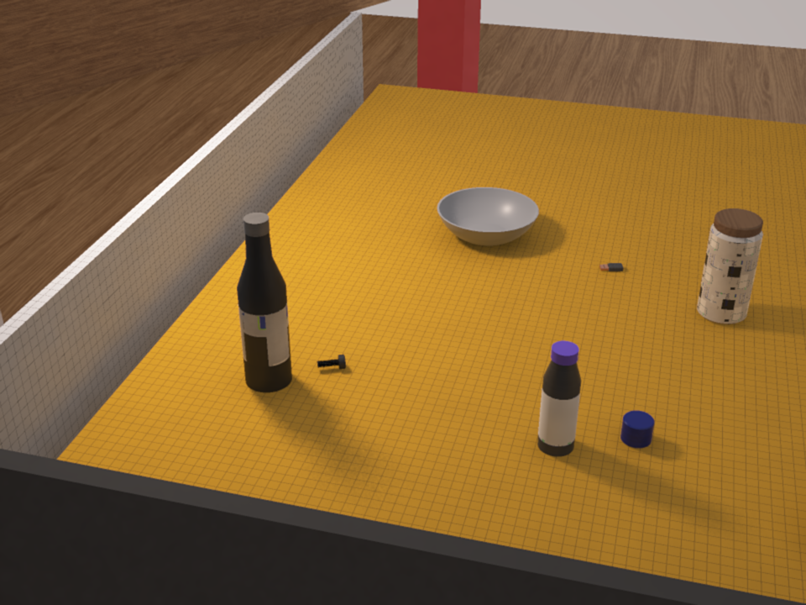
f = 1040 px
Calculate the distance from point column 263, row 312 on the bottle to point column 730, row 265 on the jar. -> Around 2.1 feet, point to point.
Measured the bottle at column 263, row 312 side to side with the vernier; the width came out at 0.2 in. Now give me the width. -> That 0.2 in doesn't fit this picture. I'd estimate 0.2 feet.
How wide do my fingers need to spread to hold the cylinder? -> I'd put it at 0.1 feet.
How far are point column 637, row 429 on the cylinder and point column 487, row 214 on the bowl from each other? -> Estimated: 2 feet.
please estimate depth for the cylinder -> Depth: 4 feet.
